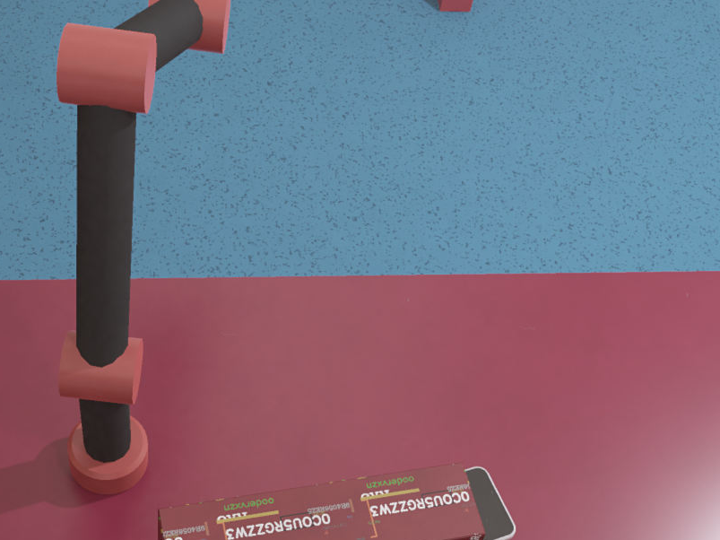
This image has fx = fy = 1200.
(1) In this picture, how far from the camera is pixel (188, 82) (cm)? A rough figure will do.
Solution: The camera is separated from pixel (188, 82) by 228 centimeters.
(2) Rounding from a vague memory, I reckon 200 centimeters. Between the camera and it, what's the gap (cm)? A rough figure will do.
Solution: The camera is separated from pixel (188, 82) by 228 centimeters.
